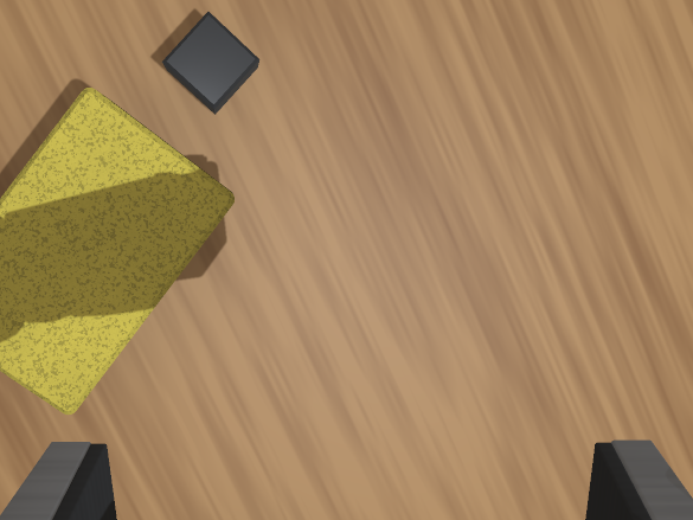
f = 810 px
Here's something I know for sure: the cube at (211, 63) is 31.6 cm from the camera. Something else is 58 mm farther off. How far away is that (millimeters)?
374

